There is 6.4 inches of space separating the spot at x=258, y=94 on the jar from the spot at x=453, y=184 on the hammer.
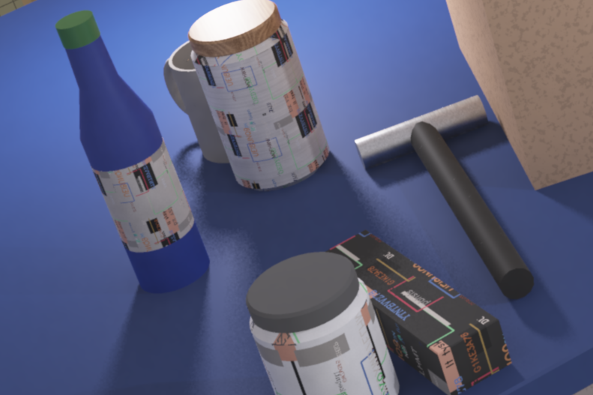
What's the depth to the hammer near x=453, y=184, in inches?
It's 45.6 inches away.
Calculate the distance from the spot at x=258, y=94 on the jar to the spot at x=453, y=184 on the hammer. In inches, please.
It's 6.4 inches, as stated.
